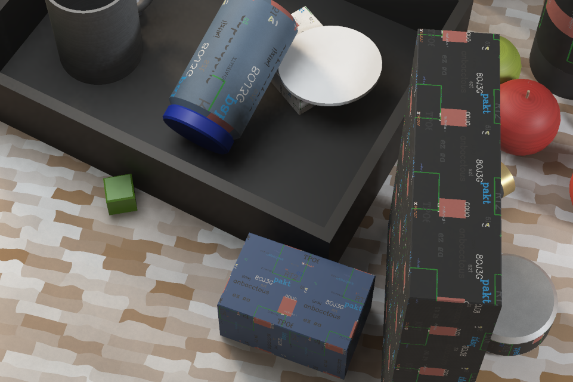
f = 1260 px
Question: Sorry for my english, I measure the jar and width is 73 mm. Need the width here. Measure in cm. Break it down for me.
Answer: Real size ≈ 7.3 cm (as stated)
Answer: 7.3 cm
